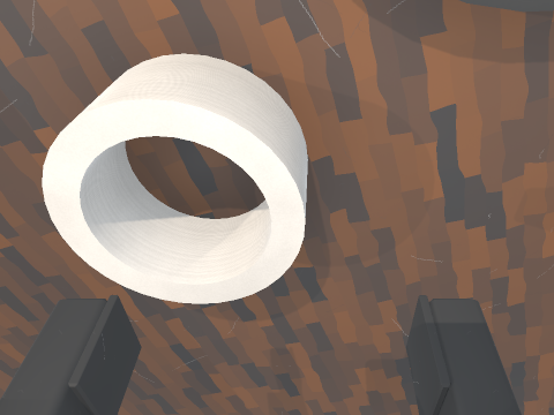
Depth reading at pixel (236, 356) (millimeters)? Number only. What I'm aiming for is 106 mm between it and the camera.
314
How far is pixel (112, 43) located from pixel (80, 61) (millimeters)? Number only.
18
